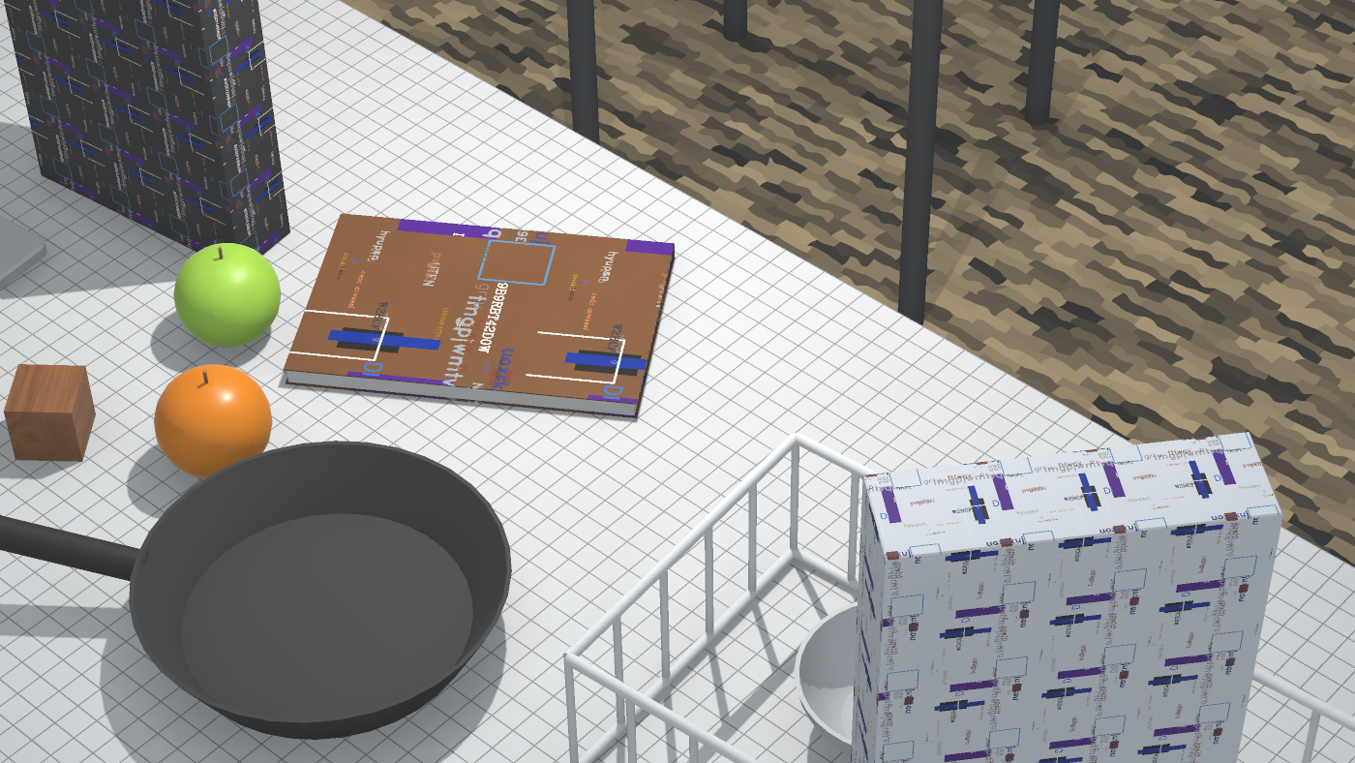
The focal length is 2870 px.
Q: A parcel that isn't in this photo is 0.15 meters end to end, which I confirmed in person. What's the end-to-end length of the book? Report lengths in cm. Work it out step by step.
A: Depth ≈ 202.6 cm
Edges: (310, 297), (657, 331)
Apparent span = sqrt((657 - 310)^2 + (331 - 297)^2) = 349 px
Actual span = depth * apparent span / focal length = 202.6 * 349 / 2870 = 24.6 cm
